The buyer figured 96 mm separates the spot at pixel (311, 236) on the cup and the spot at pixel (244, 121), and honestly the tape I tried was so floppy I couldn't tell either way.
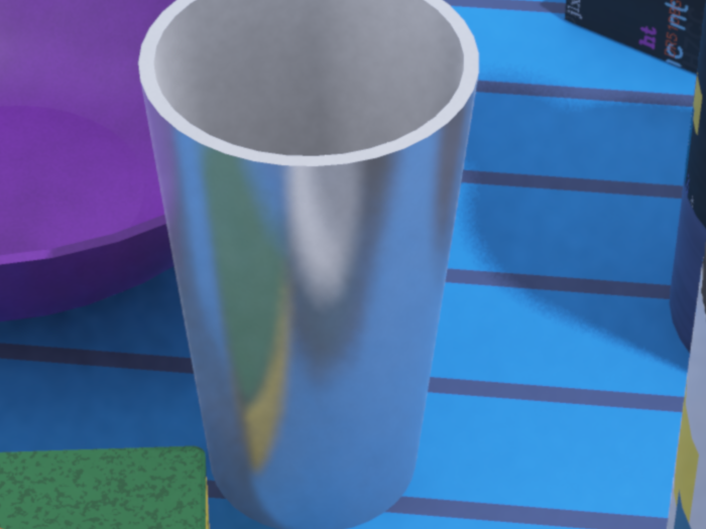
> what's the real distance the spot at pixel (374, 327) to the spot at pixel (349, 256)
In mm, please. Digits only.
24
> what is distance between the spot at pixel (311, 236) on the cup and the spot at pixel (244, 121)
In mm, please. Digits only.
60
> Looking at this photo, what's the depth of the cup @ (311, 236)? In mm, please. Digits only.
469
